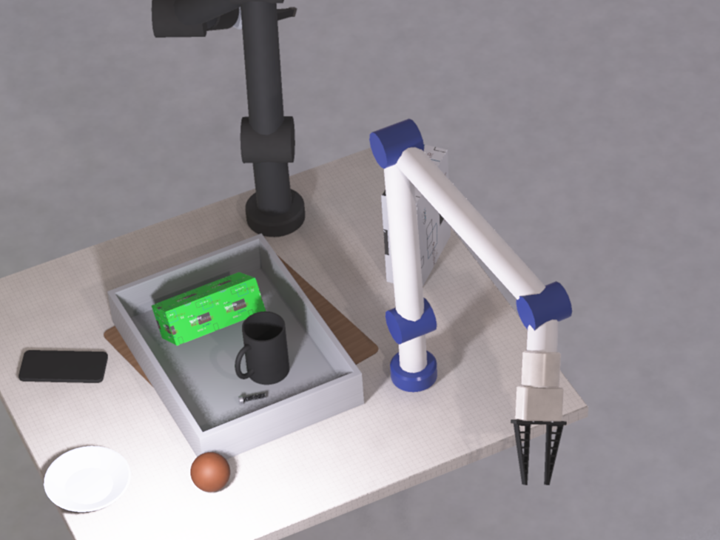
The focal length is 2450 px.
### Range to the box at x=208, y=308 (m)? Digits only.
4.24

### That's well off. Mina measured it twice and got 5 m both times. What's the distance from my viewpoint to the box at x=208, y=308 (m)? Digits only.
5

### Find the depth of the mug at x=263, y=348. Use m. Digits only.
4.9

